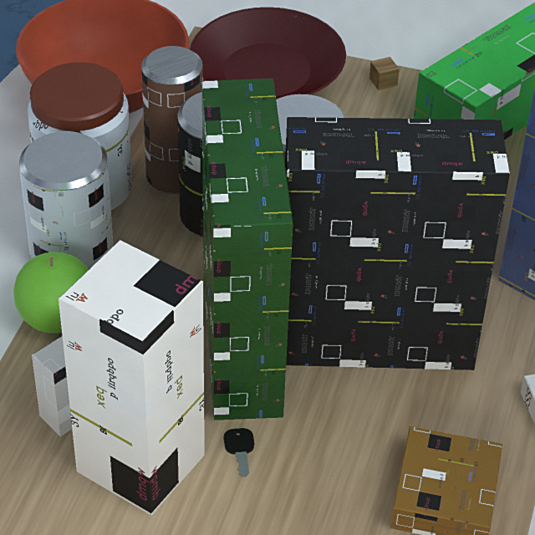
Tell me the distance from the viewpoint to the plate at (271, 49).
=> 153.6 centimetres
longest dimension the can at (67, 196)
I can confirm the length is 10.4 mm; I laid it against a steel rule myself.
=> 10.4 mm can't be right. It looks like about 10.4 centimetres.
